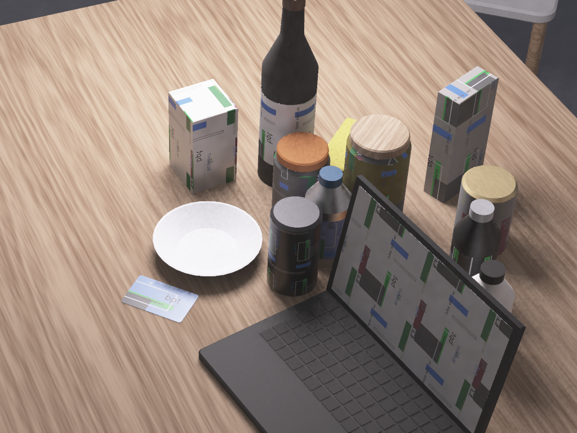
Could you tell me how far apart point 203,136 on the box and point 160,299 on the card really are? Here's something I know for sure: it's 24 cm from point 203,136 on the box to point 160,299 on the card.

24 cm.

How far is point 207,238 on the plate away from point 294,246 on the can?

18 cm.

